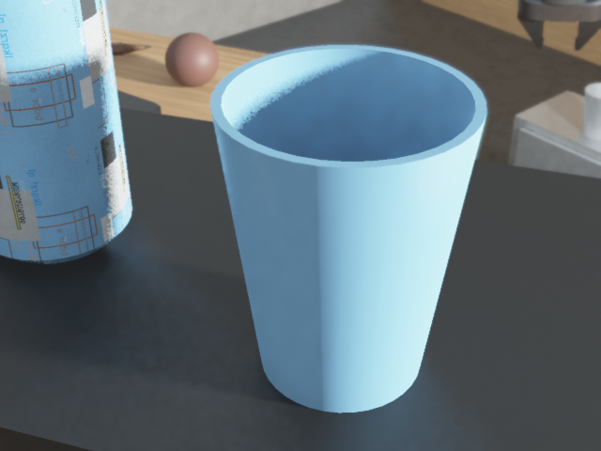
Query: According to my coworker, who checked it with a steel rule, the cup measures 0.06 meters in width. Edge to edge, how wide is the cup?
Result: Using the given value, 0.06 meters.
